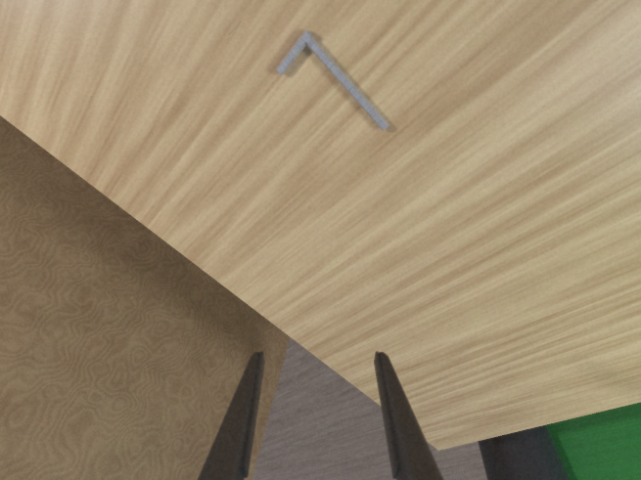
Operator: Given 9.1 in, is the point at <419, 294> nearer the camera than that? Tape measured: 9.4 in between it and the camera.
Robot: no
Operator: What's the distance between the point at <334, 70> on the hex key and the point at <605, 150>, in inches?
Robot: 5.7 in
